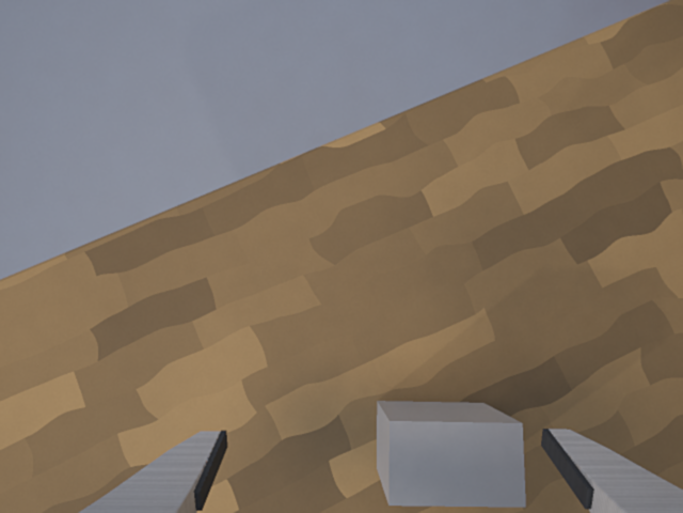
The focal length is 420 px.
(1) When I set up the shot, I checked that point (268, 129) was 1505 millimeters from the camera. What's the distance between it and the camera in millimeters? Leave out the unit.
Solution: 1505
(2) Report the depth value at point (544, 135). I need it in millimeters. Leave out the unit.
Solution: 312
